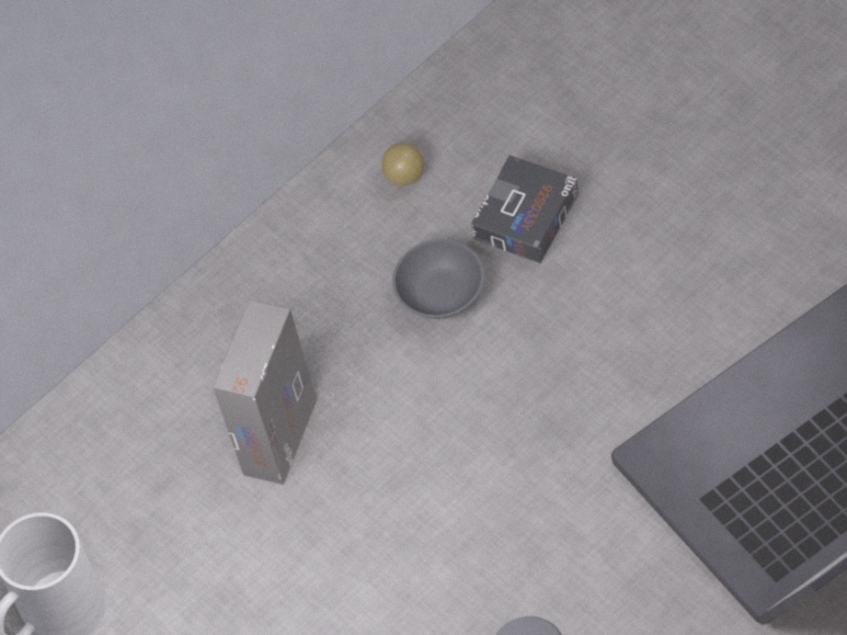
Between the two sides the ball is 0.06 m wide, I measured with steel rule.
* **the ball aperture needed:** 0.06 m
